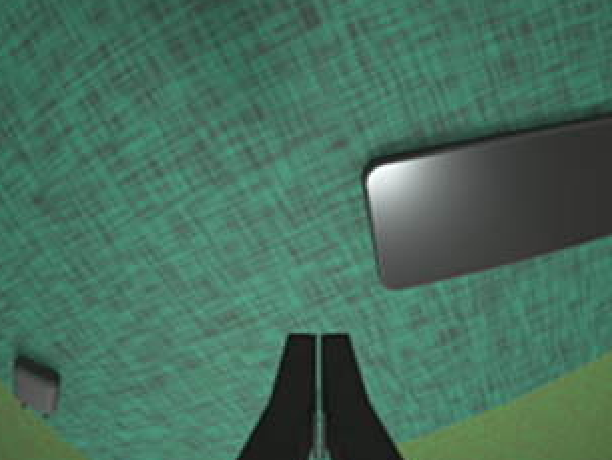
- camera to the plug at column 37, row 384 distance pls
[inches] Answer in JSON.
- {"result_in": 9.5}
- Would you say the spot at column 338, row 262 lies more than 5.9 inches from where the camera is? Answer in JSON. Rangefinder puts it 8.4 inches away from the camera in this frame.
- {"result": true}
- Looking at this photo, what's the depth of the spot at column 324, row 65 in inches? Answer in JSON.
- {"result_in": 6.6}
